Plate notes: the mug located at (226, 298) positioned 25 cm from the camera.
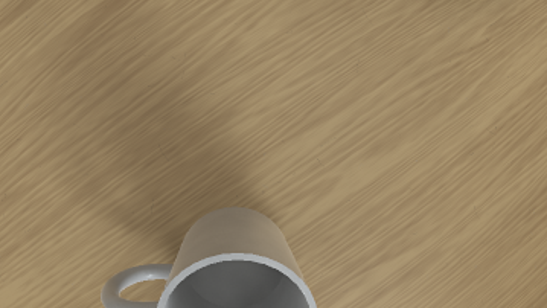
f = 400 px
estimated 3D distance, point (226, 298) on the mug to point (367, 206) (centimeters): 11.3
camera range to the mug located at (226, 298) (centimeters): 25
